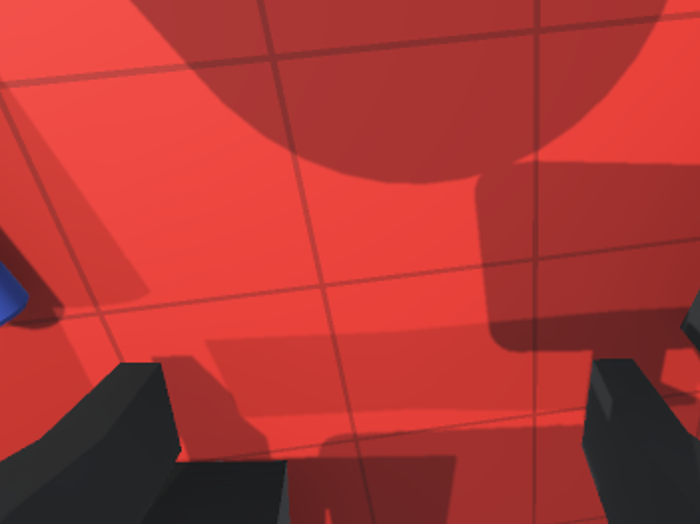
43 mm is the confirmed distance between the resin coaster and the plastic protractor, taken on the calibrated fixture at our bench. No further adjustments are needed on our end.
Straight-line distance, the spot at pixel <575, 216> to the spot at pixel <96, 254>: 85 mm.
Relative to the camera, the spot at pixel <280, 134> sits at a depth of 98 mm.
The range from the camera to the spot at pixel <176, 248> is 108 mm.
